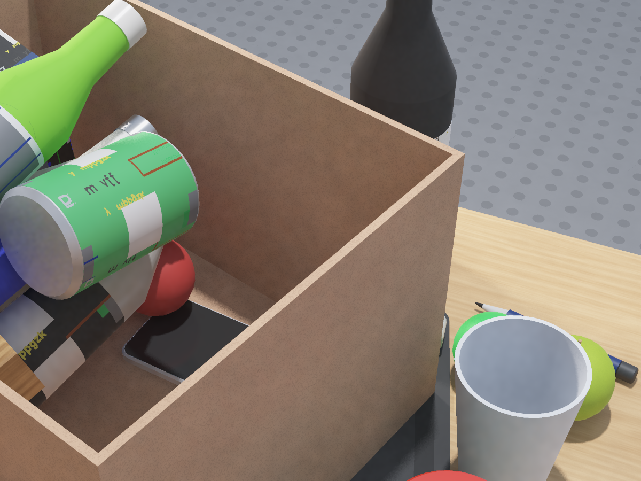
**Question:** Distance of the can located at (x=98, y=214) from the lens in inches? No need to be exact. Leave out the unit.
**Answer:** 27

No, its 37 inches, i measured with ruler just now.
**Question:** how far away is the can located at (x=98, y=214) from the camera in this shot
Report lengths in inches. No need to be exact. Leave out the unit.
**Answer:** 37

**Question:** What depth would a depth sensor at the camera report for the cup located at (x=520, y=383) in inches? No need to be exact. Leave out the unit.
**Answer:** 43

